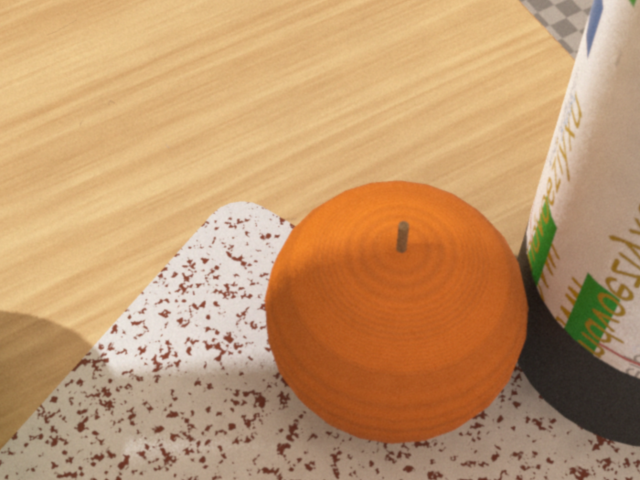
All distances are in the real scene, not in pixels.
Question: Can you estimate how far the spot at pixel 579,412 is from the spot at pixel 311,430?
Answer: ~0.073m

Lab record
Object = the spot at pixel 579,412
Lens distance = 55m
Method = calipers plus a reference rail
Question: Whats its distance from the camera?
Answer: I think there's been a mix-up: it looks like 0.274m, not 55m.

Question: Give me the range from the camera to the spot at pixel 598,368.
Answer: ~0.25m

